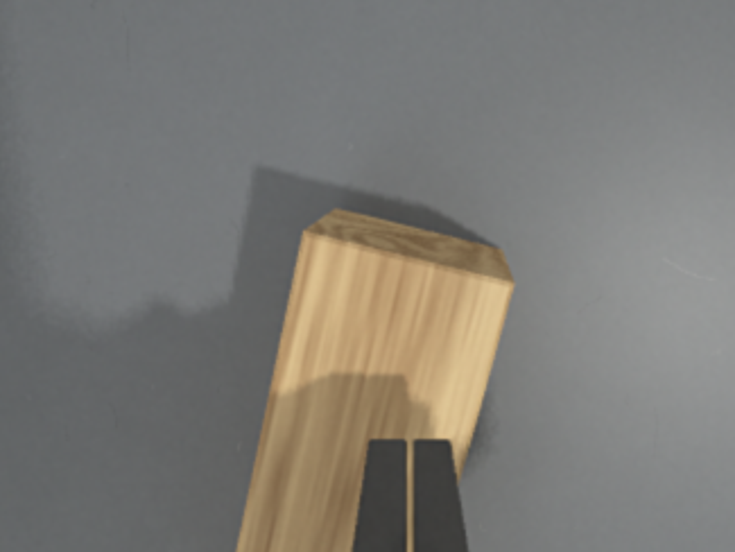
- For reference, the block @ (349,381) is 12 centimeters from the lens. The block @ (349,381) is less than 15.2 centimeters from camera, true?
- yep
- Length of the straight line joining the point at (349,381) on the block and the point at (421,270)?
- 2 centimeters
